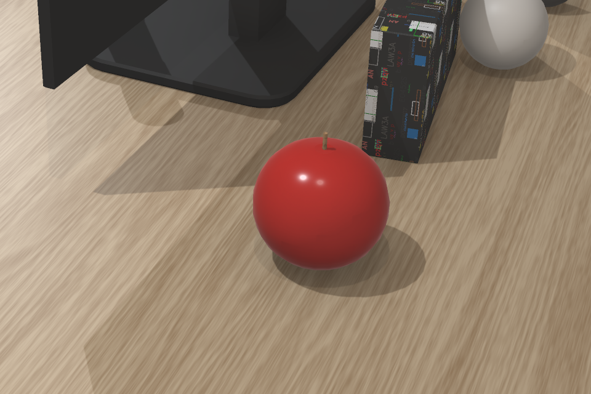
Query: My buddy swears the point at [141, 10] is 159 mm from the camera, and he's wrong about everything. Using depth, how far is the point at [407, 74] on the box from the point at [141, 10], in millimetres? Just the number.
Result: 180
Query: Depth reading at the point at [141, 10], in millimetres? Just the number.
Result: 854
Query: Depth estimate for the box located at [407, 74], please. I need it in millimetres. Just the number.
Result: 834
